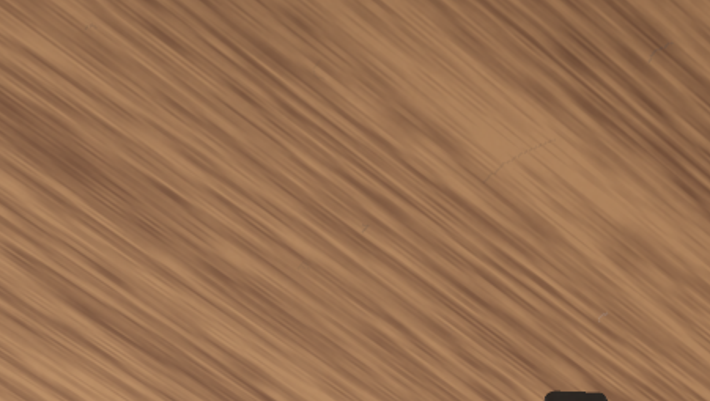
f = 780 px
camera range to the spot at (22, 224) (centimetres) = 20
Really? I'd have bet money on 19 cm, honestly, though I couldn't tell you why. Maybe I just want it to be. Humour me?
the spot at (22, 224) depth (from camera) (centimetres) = 20
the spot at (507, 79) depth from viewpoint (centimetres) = 18
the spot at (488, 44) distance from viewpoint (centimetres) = 18
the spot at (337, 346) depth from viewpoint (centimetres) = 21
